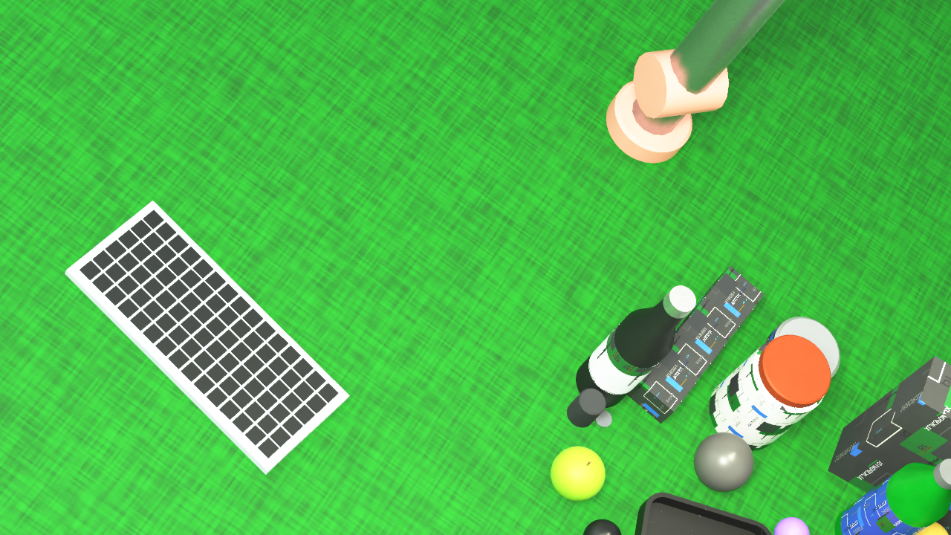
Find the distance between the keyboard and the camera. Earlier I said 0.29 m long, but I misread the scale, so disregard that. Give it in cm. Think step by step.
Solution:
True span: about 30.1 cm
Edges: (108, 236), (307, 435)
Span in the image = sqrt((307 - 108)^2 + (435 - 236)^2) = 281 px
Focal length: about 2210 px
Distance = focal length * true span / span in the image = 2210 * 30.1 / 281 = 236.7 cm
